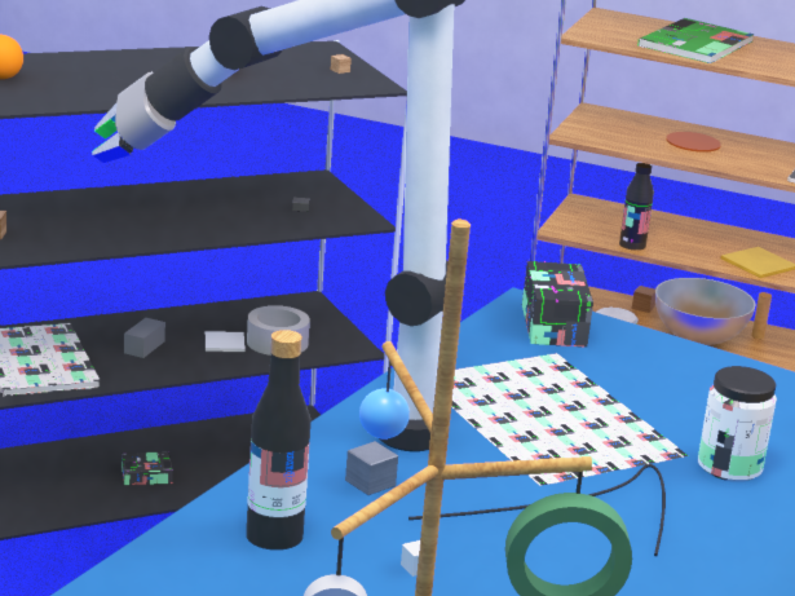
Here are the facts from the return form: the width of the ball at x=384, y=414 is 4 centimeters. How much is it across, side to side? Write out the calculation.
Physical size ≈ 4.0 cm (from the question)
No estimate is needed, so the answer is 4.0 cm.
